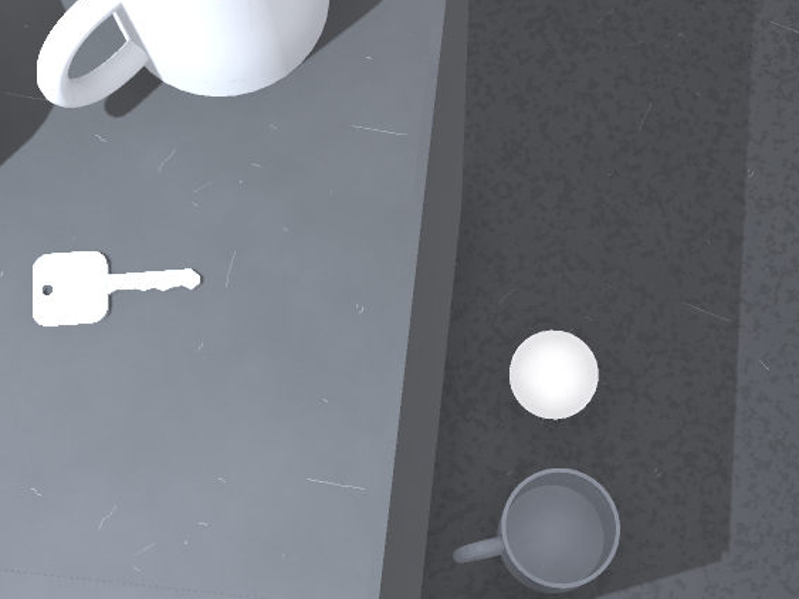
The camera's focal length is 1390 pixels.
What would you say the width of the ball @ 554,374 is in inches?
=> 2.6 inches.
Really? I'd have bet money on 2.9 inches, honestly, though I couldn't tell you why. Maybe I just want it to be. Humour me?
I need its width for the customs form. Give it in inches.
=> 2.6 inches.
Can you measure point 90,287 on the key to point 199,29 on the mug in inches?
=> 3.9 inches.
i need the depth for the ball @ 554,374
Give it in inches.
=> 40.9 inches.
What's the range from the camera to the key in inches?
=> 19 inches.
